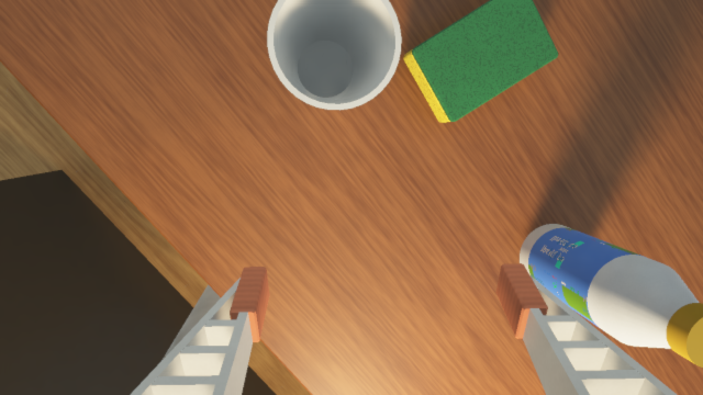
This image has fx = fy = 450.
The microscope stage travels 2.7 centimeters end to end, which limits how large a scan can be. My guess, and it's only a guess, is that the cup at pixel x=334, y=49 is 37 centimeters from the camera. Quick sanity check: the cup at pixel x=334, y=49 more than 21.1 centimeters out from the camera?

Yes.

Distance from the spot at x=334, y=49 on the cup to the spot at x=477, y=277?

21.5 centimeters.

